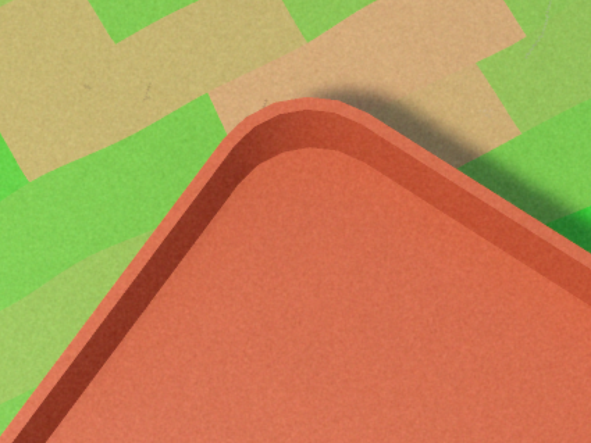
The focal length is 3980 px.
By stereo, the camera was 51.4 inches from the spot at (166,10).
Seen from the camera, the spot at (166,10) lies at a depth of 51.4 inches.
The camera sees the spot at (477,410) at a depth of 49.2 inches.
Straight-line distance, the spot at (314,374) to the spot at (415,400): 1.3 inches.
